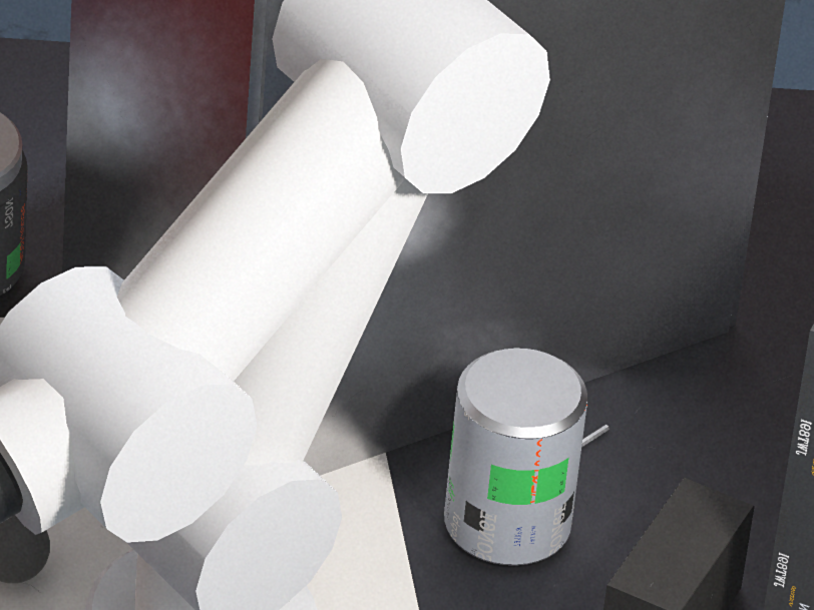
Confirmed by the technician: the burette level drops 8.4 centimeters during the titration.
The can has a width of 7 centimeters.
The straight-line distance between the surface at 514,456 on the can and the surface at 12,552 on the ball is 29 centimeters.
